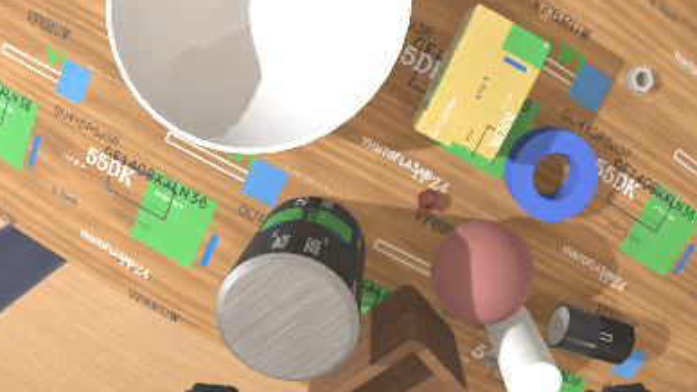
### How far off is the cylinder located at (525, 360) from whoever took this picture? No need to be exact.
29 centimetres

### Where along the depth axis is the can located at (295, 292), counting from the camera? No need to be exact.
24 centimetres

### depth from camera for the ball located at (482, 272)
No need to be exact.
29 centimetres

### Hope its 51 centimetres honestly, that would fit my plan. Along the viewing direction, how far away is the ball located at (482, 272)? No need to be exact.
29 centimetres

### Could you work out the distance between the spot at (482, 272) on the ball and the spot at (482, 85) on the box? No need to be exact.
11 centimetres

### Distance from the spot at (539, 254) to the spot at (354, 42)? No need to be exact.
19 centimetres

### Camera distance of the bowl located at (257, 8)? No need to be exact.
31 centimetres

